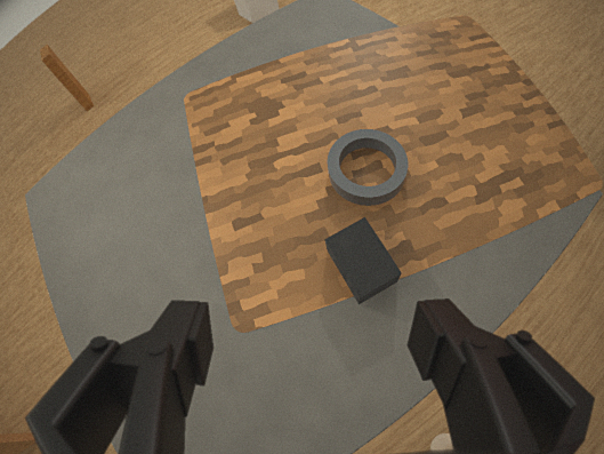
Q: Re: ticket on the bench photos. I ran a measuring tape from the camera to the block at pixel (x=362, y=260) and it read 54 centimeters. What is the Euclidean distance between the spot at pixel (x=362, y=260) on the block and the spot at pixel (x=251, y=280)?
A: 20 centimeters
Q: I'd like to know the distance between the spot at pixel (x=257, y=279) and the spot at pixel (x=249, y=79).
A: 49.4 centimeters
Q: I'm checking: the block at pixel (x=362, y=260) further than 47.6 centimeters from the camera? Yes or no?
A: Yes
